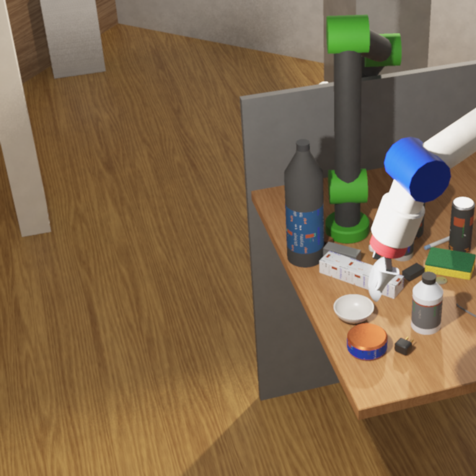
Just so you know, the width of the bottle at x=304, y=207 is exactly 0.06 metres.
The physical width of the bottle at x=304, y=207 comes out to 0.06 metres.
